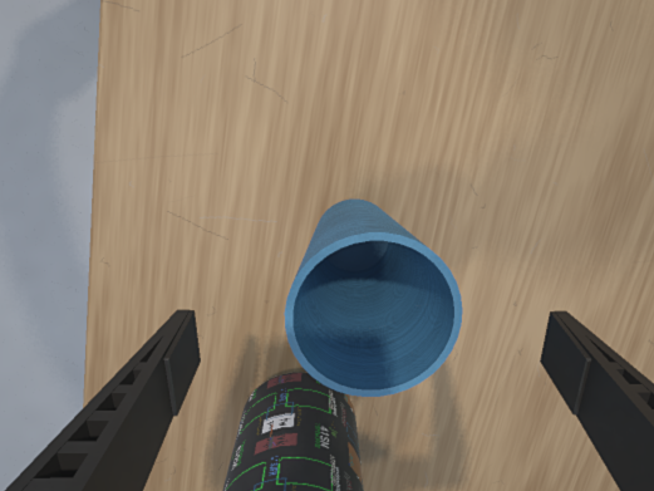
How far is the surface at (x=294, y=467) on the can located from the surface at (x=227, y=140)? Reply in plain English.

~173 mm

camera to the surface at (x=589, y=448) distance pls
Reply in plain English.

The depth is 335 mm.

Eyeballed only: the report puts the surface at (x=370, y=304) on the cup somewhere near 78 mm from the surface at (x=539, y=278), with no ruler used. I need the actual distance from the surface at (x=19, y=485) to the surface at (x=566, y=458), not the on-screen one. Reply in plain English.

It comes to 356 mm.

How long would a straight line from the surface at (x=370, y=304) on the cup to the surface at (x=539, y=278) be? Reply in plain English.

Approximately 120 mm.

